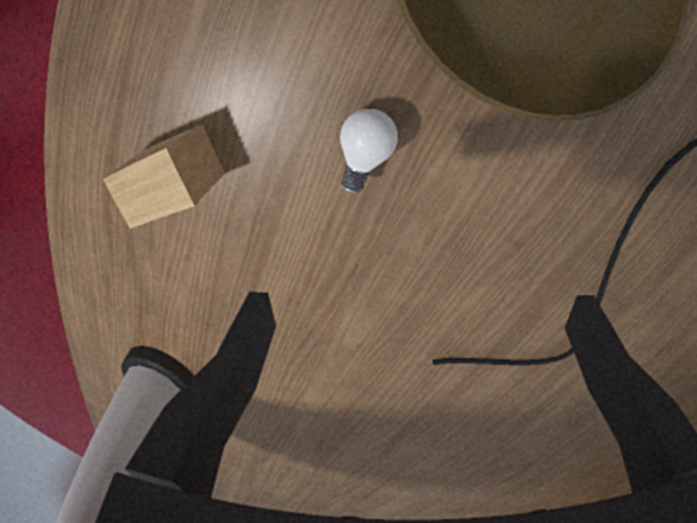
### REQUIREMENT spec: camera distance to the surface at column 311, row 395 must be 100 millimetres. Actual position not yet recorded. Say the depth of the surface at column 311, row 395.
About 378 millimetres.

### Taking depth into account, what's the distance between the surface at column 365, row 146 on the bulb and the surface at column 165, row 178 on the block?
About 113 millimetres.

